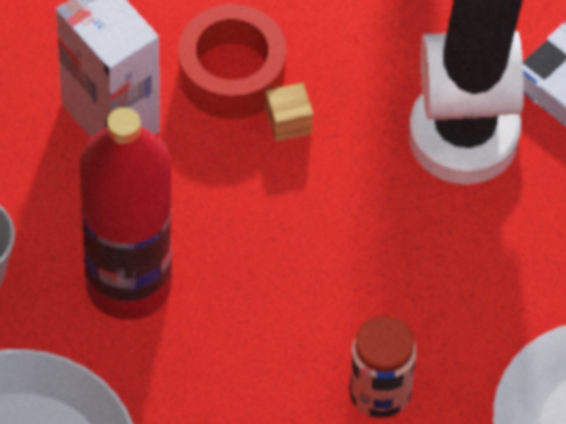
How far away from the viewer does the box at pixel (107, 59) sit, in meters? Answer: Roughly 3.63 metres from the viewpoint.
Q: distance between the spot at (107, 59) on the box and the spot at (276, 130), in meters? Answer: That's roughly 0.23 metres.
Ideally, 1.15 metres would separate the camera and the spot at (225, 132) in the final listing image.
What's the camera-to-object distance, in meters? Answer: Approximately 3.8 metres.
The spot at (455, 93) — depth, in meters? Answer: About 3.66 metres.
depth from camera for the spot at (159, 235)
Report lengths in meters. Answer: Somewhere near 3.57 metres.
